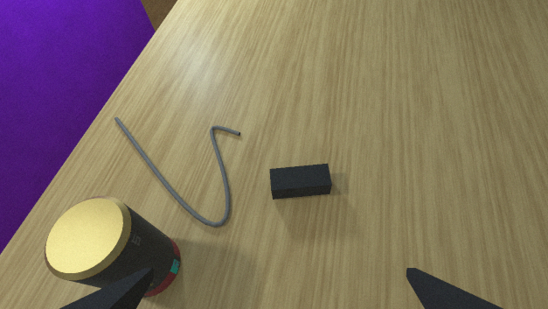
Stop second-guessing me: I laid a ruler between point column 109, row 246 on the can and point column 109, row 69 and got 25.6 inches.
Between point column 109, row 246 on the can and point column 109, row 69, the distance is 25.6 inches.
